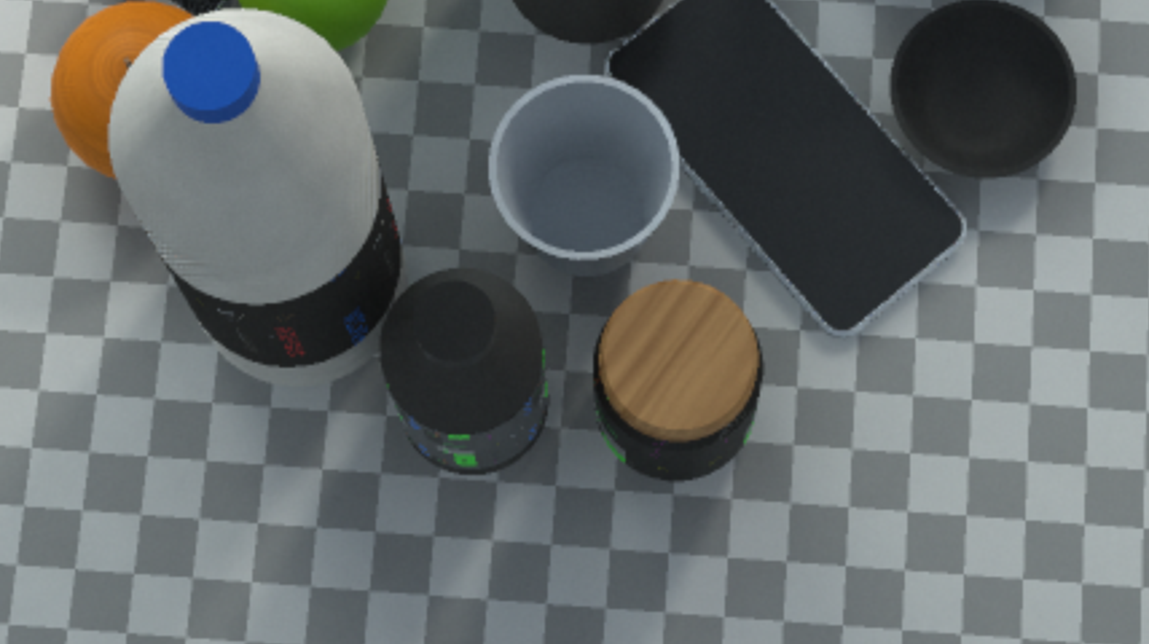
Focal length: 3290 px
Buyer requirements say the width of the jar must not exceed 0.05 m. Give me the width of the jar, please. about 0.06 m
